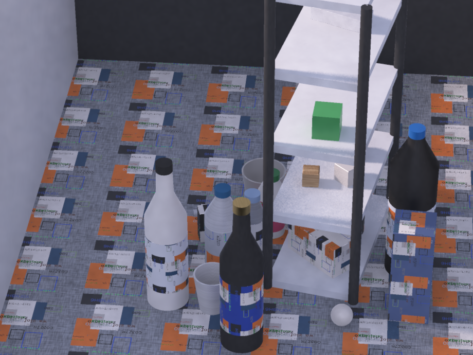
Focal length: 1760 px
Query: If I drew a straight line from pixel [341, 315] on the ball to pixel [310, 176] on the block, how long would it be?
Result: 0.26m.
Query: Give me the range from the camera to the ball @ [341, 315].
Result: 3.12m.
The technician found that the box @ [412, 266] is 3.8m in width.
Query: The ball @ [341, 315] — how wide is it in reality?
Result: 0.04m.
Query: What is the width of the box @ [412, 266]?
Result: That 3.8m doesn't fit this picture. I'd estimate 0.07m.
